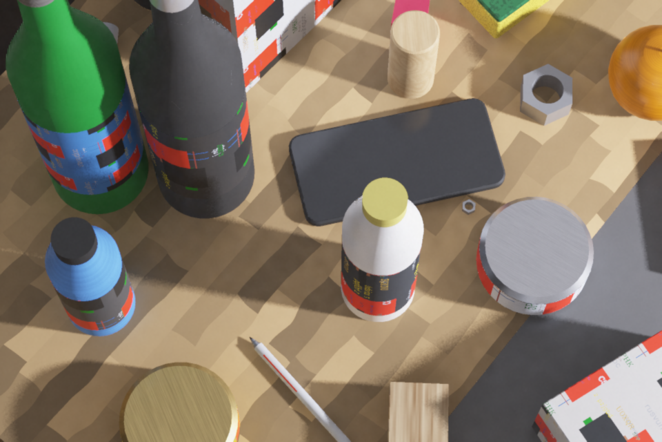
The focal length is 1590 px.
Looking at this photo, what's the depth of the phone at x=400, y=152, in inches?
About 48.5 inches

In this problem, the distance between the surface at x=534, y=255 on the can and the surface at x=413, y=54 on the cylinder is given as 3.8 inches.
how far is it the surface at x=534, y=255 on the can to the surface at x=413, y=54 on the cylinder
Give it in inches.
3.8 inches

